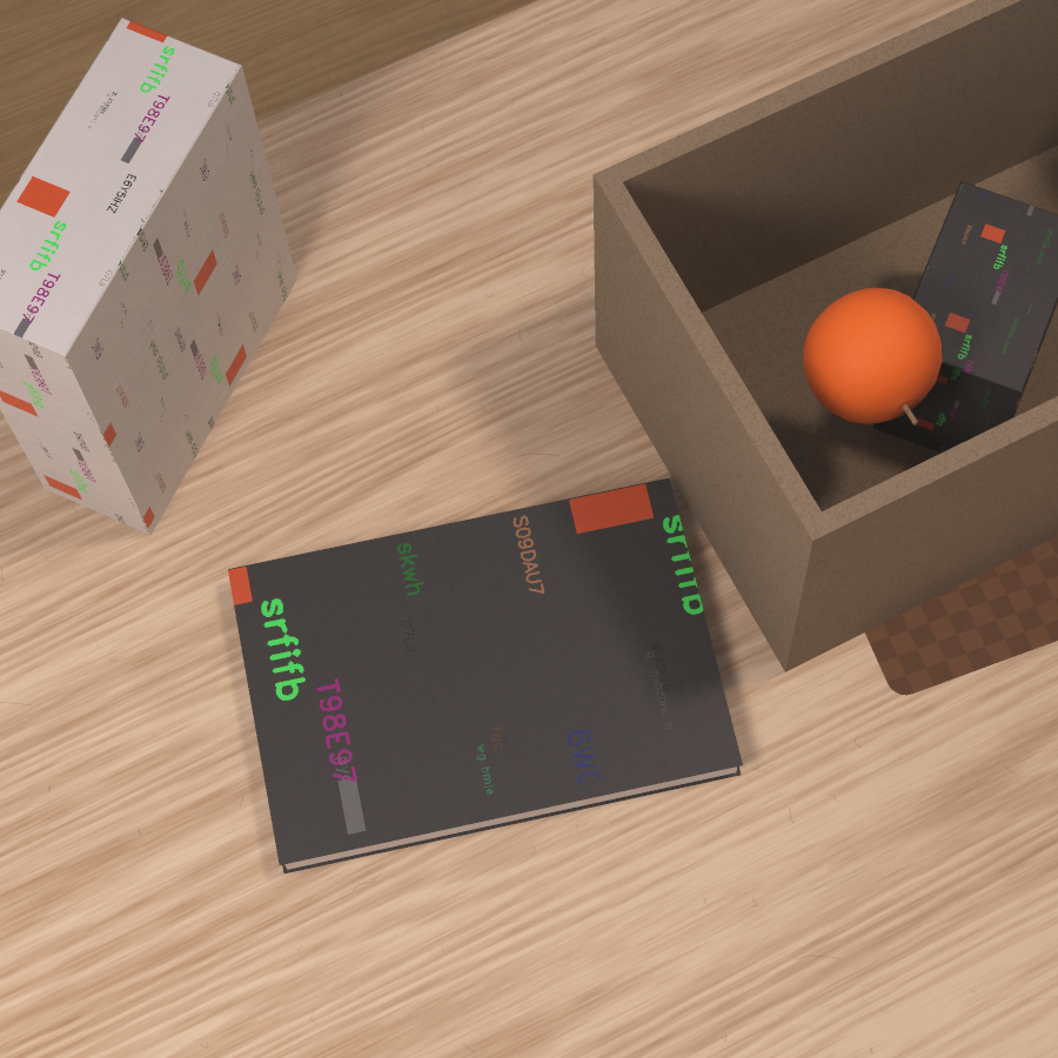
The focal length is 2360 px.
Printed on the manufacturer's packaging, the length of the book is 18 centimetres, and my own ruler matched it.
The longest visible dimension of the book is 18 centimetres.
